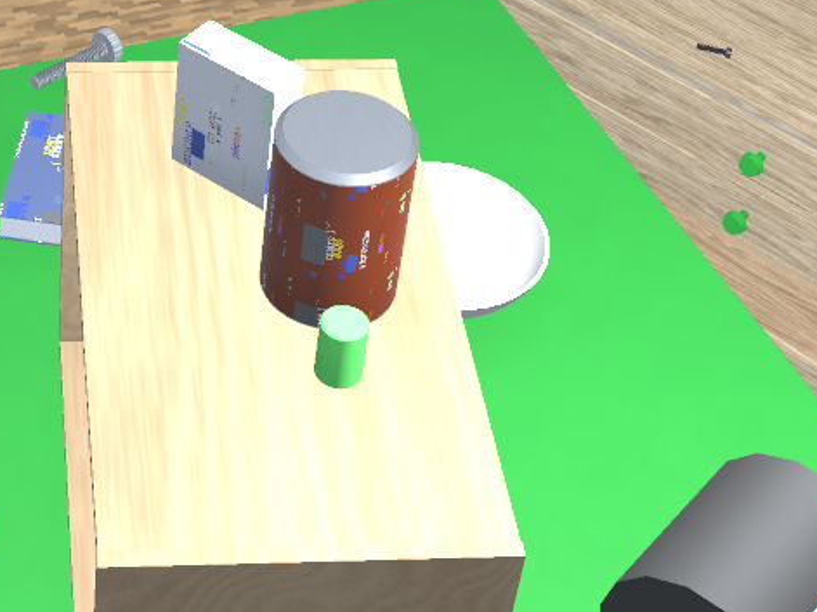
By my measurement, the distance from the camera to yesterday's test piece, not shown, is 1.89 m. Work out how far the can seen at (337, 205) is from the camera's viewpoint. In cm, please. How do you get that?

Real size ~ 7.1 cm
Opposite edges: (267, 201), (406, 218)
Apparent size = sqrt((406 - 267)**2 + (218 - 201)**2) = 140 px
Focal length ~ 2110 px
Depth = focal length * real size / apparent size = 2110 * 7.1 / 140 = 107.0 cm
